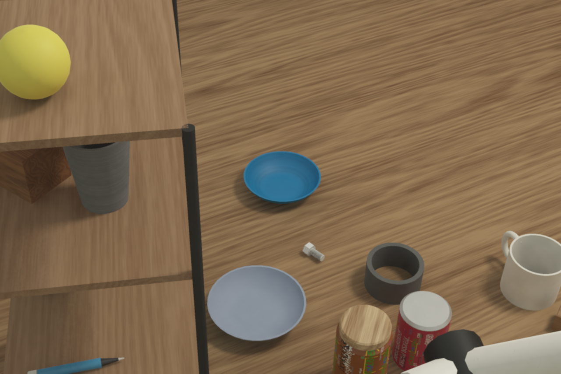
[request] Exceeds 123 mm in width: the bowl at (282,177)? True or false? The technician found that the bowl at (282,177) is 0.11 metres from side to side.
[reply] False.
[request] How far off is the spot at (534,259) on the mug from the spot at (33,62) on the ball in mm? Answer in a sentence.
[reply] The Euclidean distance from the spot at (33,62) on the ball to the spot at (534,259) on the mug measures 751 mm.
